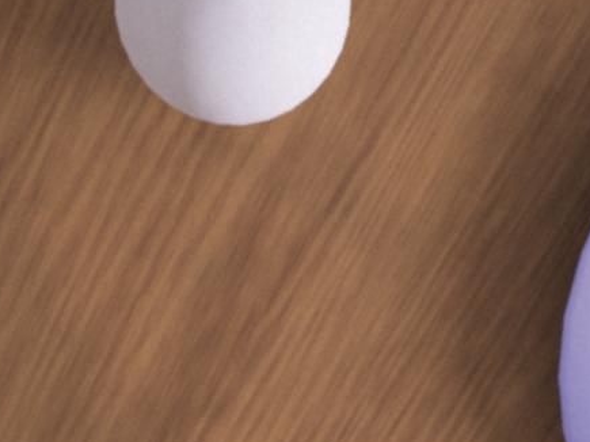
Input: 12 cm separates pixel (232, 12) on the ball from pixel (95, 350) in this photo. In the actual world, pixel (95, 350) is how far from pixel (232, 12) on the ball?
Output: 12 cm
